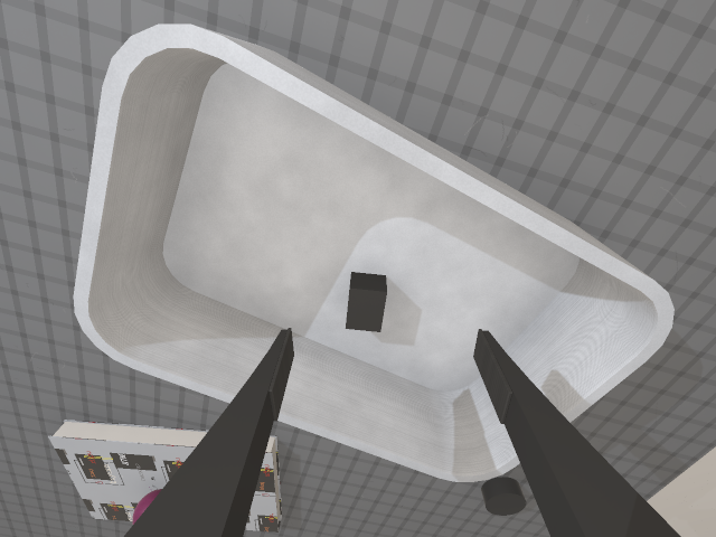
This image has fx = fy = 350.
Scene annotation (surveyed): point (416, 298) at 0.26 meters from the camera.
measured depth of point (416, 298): 0.26 meters
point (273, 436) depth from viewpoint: 0.345 meters
